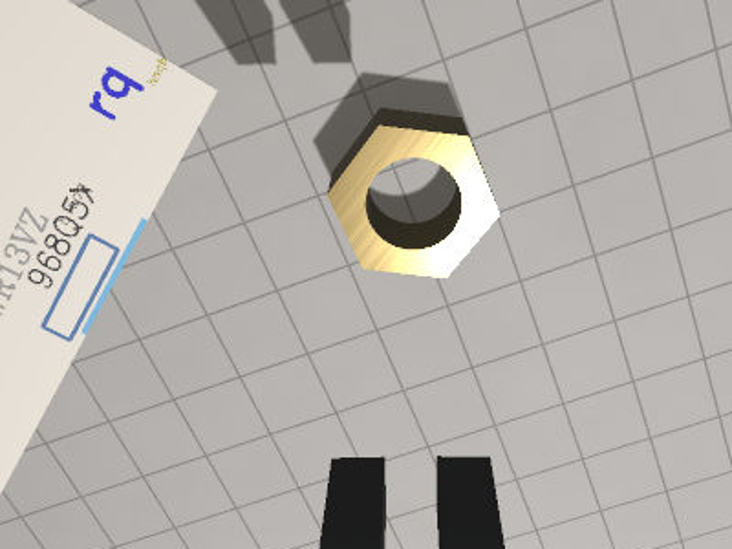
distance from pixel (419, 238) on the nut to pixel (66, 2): 10.8 centimetres
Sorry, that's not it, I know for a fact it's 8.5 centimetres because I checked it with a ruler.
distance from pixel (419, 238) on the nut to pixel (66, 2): 8.5 centimetres
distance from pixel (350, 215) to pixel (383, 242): 0.9 centimetres
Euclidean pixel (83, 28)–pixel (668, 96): 12.1 centimetres
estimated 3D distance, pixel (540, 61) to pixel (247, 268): 7.9 centimetres
